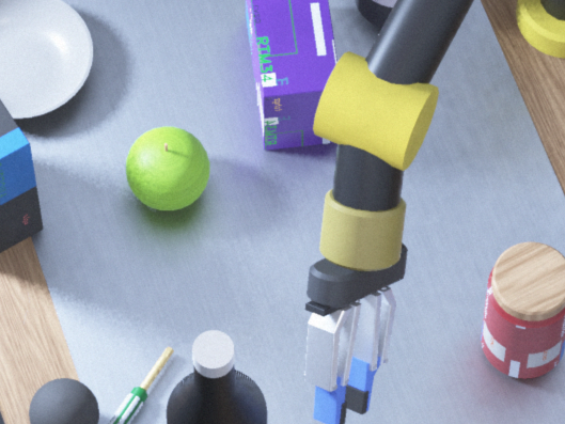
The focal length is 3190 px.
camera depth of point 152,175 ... 8.6 feet
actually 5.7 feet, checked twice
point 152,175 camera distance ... 5.7 feet
